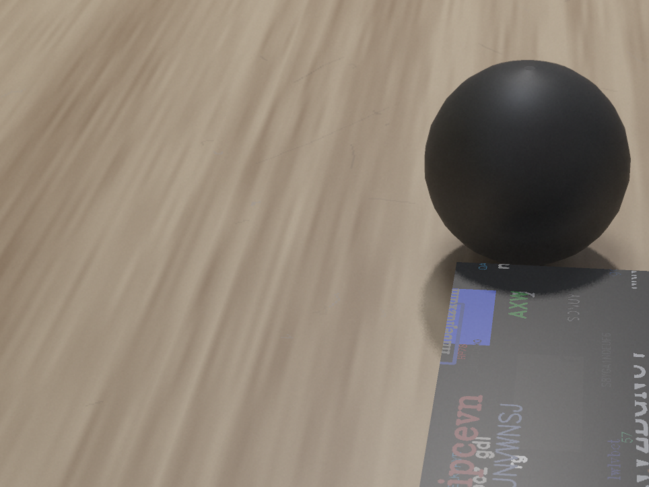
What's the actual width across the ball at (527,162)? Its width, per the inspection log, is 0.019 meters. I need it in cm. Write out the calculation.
Actual span ~ 1.9 cm (given)
There's nothing to calculate: the width is 1.9 cm.
